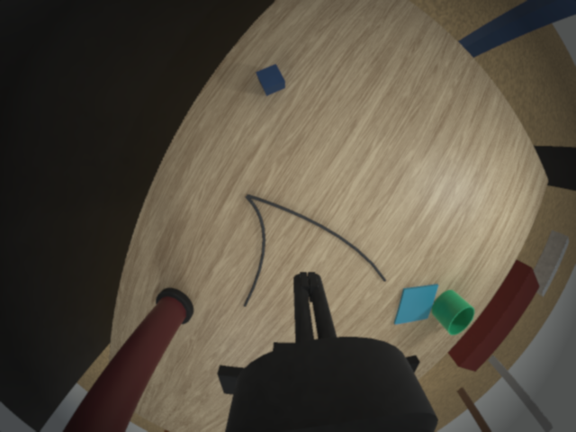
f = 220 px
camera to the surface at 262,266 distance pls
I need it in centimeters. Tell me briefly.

About 40.9 centimeters from the camera.

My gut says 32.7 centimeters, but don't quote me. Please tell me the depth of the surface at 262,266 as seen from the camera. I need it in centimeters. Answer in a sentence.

It's 40.9 centimeters away.

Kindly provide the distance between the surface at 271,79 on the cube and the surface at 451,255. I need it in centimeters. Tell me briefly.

Around 50.9 centimeters.

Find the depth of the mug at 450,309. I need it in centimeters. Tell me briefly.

Approximately 37.7 centimeters.

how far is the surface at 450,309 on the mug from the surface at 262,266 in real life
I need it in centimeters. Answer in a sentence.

My estimate is 42.7 centimeters.

